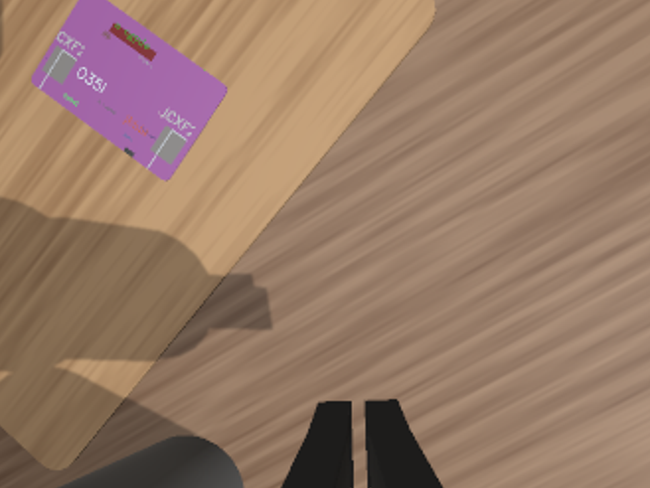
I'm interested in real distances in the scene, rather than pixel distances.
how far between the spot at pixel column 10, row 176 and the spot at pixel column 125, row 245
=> 69 mm
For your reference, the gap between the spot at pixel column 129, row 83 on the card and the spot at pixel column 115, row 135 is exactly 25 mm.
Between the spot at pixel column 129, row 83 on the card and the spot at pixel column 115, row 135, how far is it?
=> 25 mm
